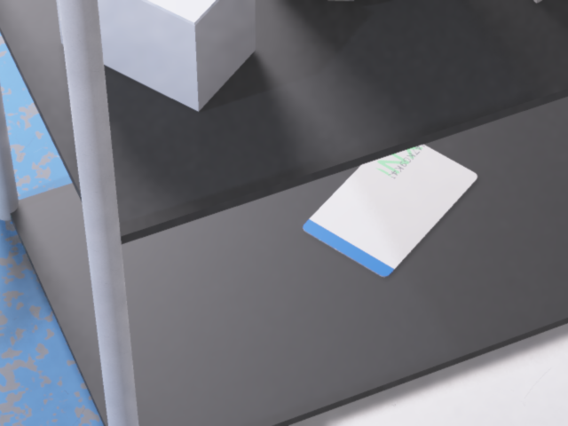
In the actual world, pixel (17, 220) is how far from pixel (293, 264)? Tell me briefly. My estimate is 146mm.
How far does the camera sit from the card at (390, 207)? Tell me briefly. It's roughly 1042mm from the lens.
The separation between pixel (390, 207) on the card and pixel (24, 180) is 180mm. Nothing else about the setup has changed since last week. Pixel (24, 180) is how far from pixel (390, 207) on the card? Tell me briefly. 180mm, going by the figure you gave.
